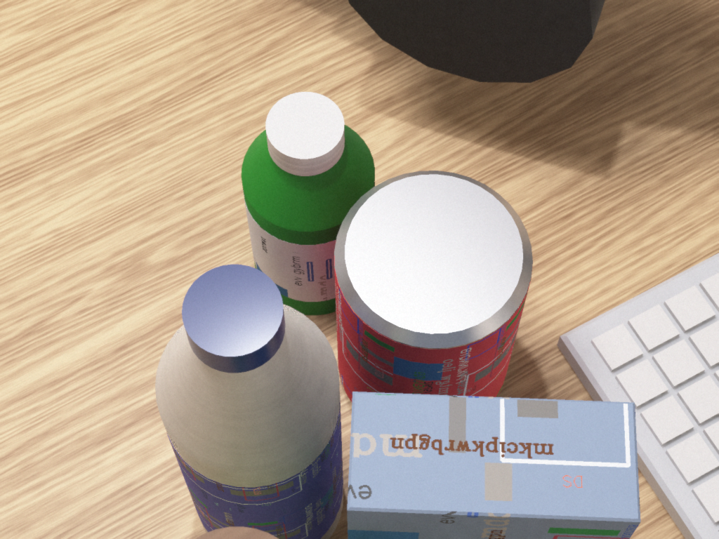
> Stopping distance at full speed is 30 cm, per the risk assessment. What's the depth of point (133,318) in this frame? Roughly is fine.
Roughly 61 cm.
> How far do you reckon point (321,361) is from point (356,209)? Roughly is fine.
I get 9 cm.
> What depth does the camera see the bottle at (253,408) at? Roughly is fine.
Estimated at 43 cm.
